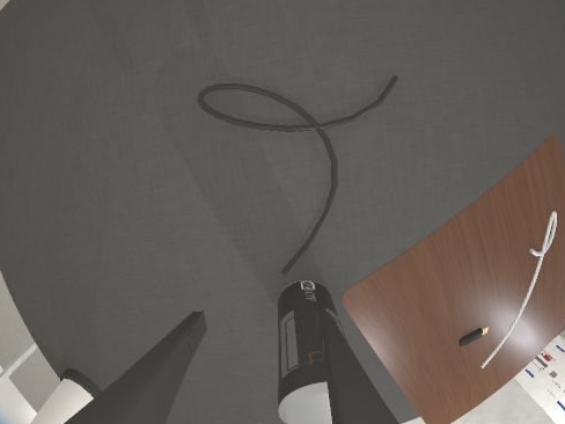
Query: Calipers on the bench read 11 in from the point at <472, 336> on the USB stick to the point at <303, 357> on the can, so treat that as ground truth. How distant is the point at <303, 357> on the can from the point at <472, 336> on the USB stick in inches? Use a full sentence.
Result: From the point at <472, 336> on the USB stick to the point at <303, 357> on the can it is 11 in.
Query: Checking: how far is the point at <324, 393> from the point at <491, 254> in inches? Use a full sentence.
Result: The direct distance between the point at <324, 393> and the point at <491, 254> works out to 10.5 in.
